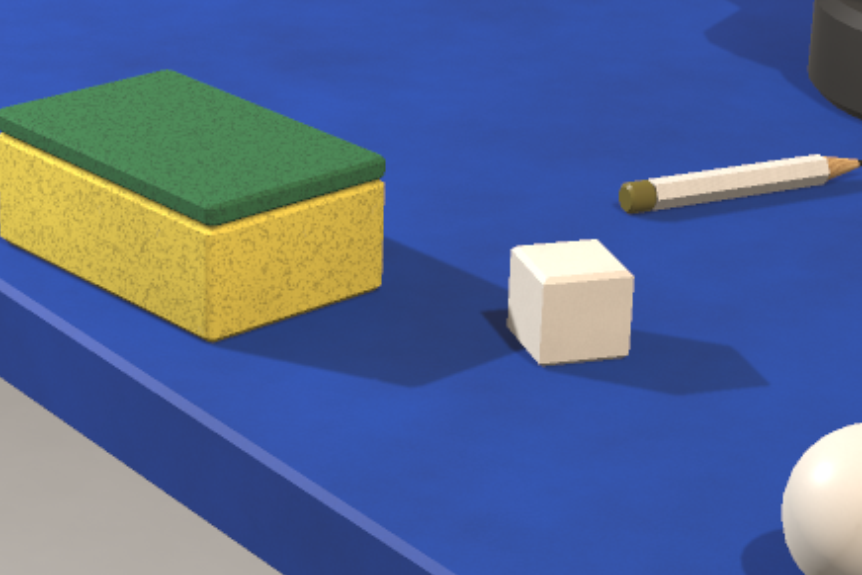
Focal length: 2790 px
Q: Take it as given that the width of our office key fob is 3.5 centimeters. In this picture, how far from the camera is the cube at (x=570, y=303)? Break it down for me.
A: Actual size ~ 3.3 cm
Opposite edges: (509, 302), (631, 302)
Apparent size = 631 - 509 = 122 px
Distance from the camera = focal length * actual size / apparent size = 2790 * 3.3 / 122 = 75.5 cm
